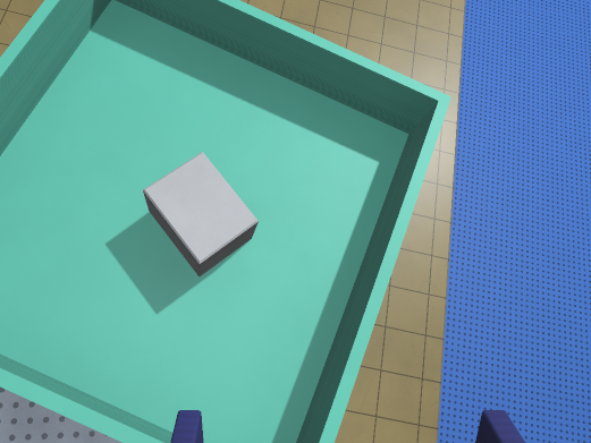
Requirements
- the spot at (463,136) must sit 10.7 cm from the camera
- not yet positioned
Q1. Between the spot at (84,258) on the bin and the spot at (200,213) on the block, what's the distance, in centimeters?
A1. 8.6

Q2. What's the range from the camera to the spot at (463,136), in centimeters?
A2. 122.9

